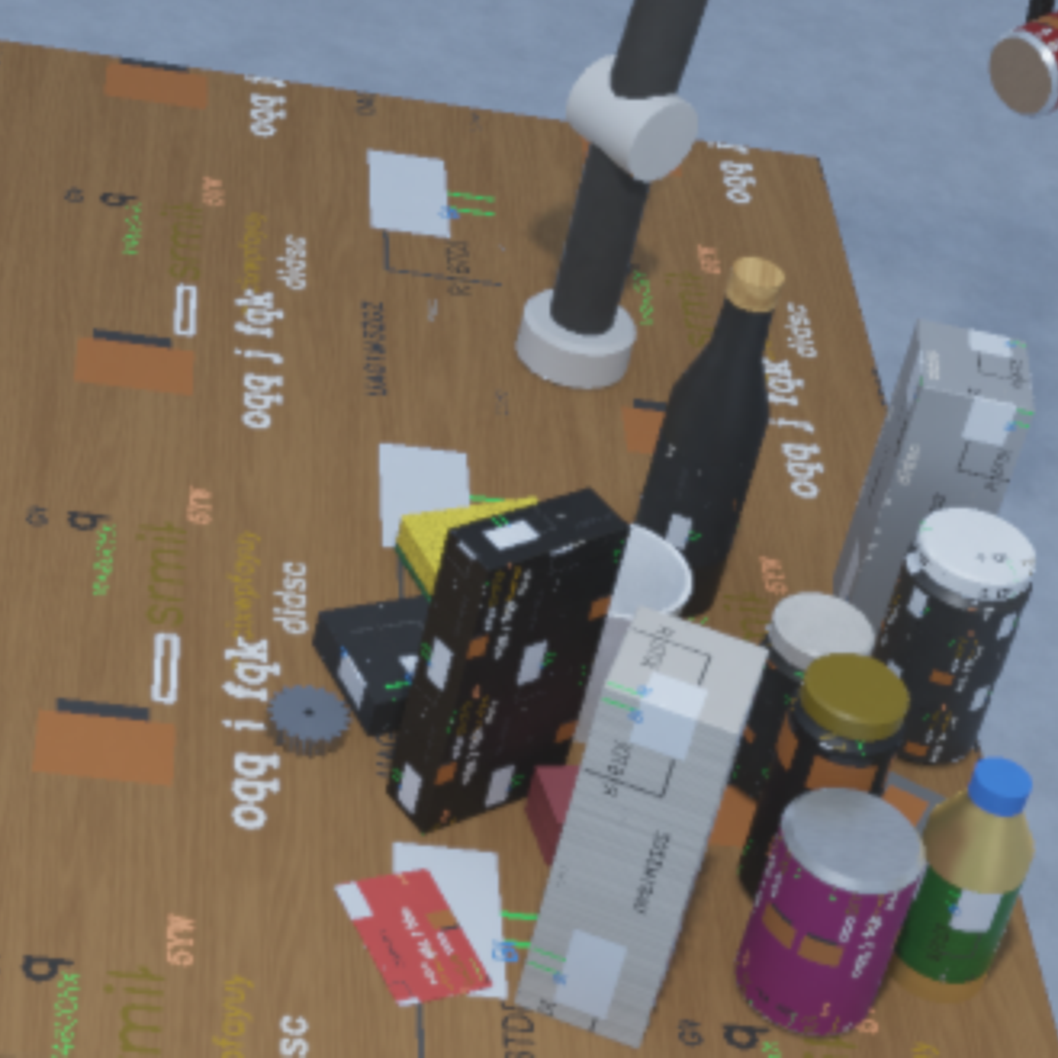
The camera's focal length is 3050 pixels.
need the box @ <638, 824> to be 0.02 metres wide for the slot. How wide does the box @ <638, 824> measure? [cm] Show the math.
Distance ~ 146.0 cm
Opposite edges: (569, 804), (704, 847)
Size in pixels = sqrt((704 - 569)**2 + (847 - 804)**2) = 142 px
Actual size = distance * size in pixels / focal length = 146.0 * 142 / 3050 = 6.8 cm
